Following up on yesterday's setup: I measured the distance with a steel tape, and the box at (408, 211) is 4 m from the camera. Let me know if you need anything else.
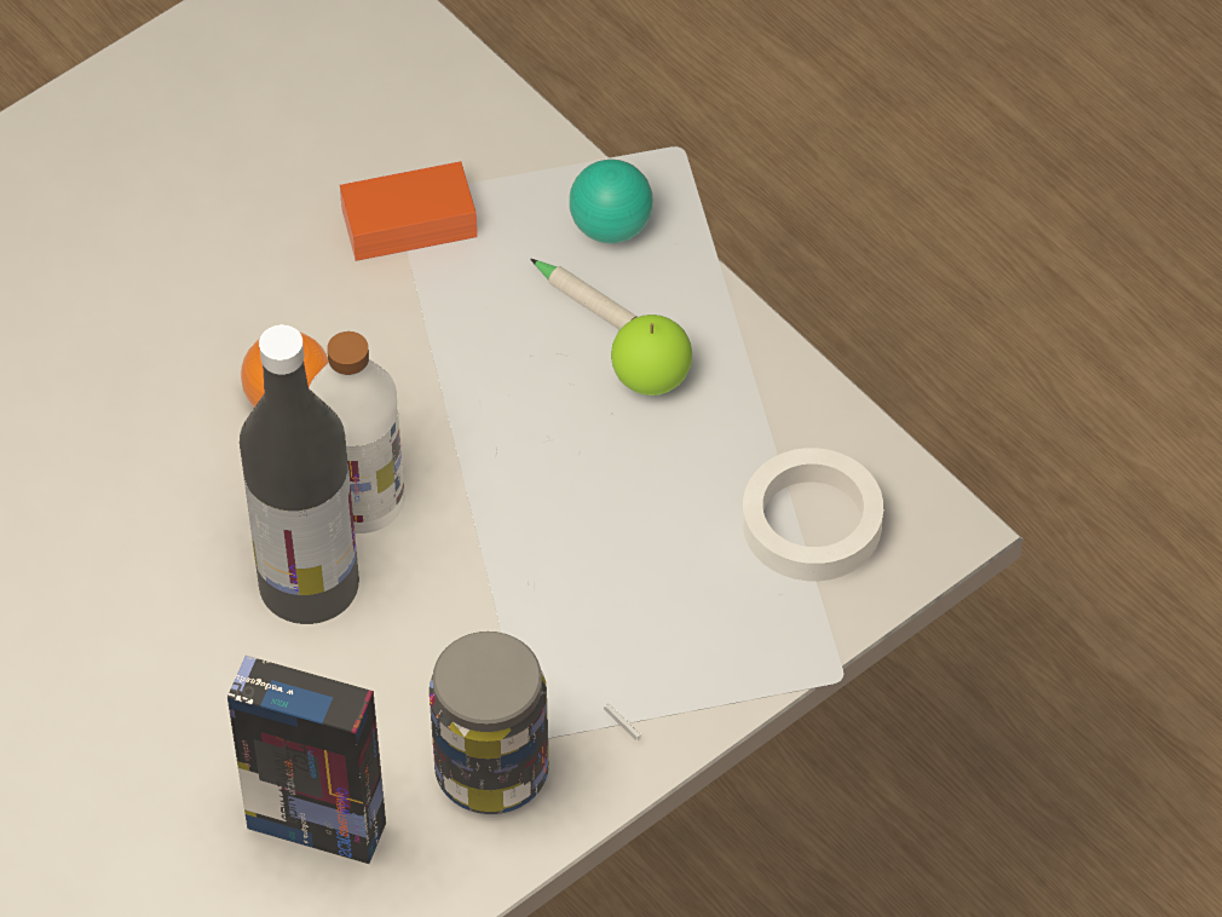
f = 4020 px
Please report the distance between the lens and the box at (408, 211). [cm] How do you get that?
Depth ~ 400.0 cm (as stated)
So the depth is 400.0 cm.
